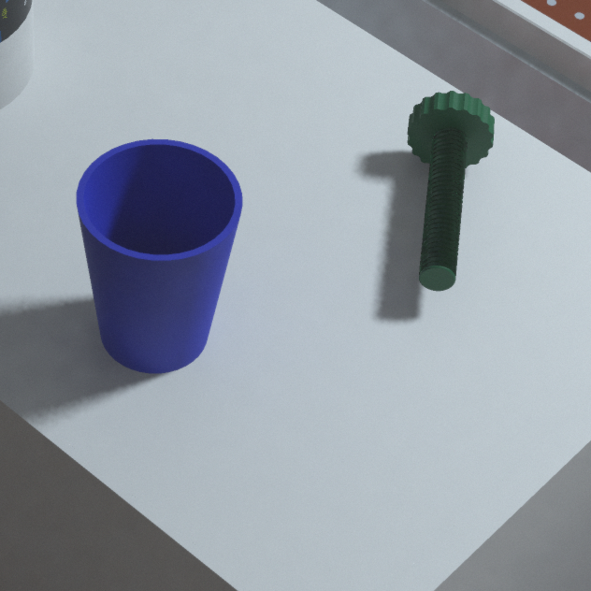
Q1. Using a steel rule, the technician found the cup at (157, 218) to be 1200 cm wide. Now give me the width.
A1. I think there's been a mix-up: it looks like 5.9 cm, not 1200 cm.

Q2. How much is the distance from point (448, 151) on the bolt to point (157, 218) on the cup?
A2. About 14.3 cm

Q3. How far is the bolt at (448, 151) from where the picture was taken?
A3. About 89.9 cm

